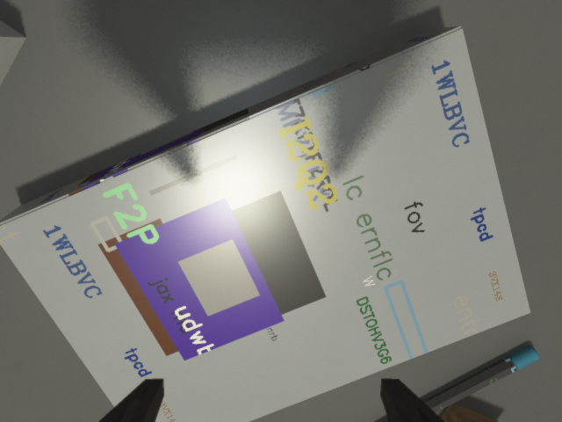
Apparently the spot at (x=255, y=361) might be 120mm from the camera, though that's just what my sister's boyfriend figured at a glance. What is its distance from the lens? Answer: 220mm
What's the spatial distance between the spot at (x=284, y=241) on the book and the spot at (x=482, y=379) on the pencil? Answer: 156mm
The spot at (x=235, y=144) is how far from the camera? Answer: 183mm
